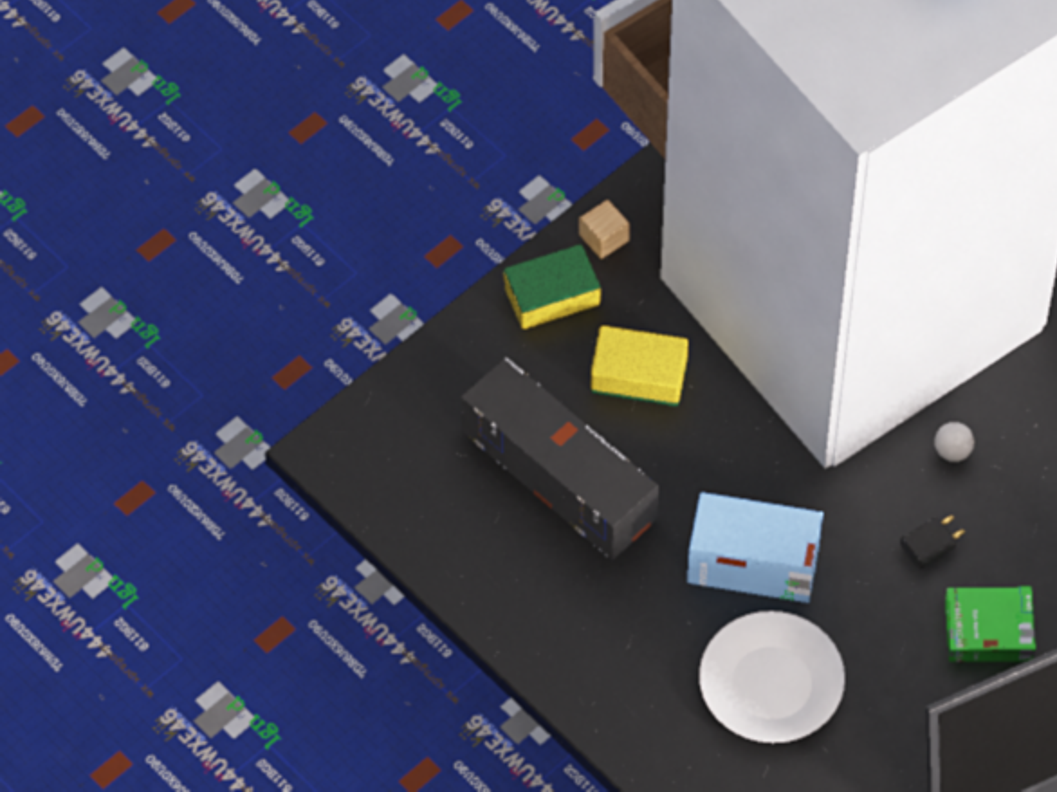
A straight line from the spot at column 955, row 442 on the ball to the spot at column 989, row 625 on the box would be 0.7 ft long.
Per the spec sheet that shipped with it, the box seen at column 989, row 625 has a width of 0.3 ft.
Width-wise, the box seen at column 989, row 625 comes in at 0.3 ft.
